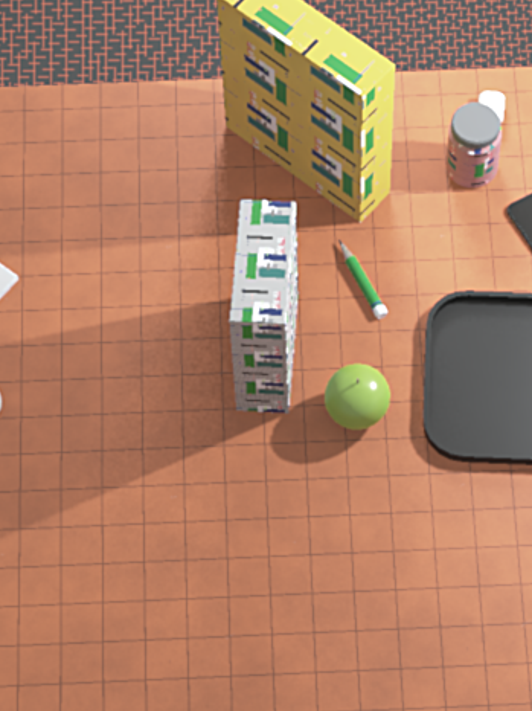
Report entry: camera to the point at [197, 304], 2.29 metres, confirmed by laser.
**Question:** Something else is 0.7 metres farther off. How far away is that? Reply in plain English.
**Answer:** It works out to 2.99 metres.

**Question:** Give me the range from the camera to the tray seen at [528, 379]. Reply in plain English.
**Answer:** Measured from the camera, the tray seen at [528, 379] is 2.24 metres away.

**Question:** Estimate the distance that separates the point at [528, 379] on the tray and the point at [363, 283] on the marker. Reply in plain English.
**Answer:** From the point at [528, 379] on the tray to the point at [363, 283] on the marker it is 0.18 metres.

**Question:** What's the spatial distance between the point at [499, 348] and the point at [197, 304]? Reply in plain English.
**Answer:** The point at [499, 348] and the point at [197, 304] are 0.28 metres apart.

